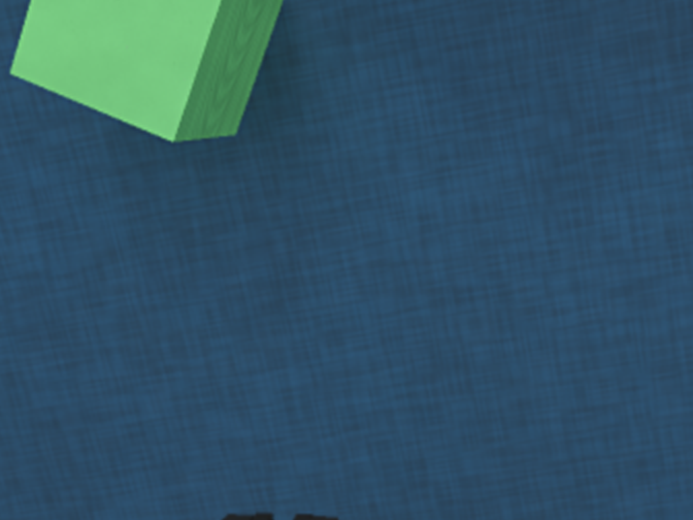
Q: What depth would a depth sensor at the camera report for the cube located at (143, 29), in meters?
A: The camera is 0.162 metres from the cube located at (143, 29).
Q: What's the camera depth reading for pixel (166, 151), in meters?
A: Roughly 0.207 metres.
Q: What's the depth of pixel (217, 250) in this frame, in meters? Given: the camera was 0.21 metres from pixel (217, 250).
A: It's 0.21 metres away.
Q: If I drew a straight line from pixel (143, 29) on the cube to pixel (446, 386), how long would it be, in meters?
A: 0.119 metres
